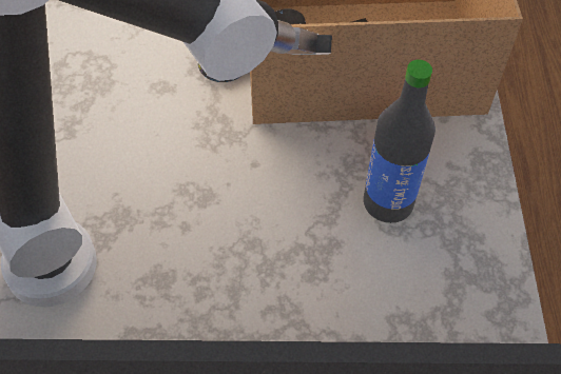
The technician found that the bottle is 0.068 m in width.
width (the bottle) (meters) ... 0.068
